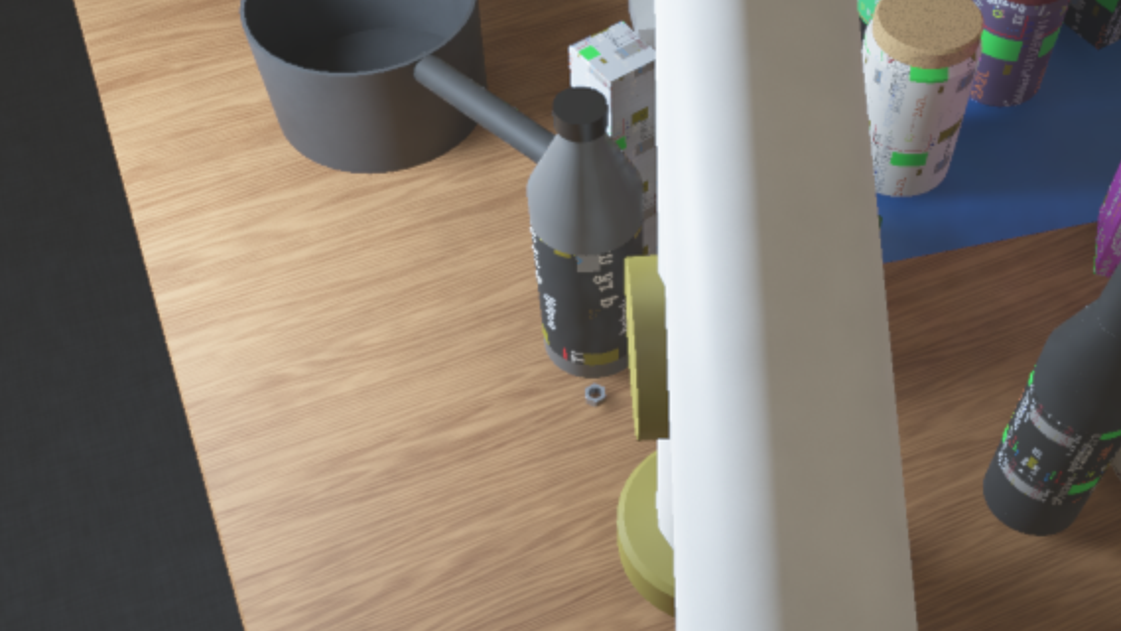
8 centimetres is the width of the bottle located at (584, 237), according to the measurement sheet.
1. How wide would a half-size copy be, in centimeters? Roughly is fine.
4 centimetres
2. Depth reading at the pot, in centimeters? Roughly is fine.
Approximately 122 centimetres
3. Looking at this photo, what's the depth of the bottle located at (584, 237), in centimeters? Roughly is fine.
Approximately 85 centimetres
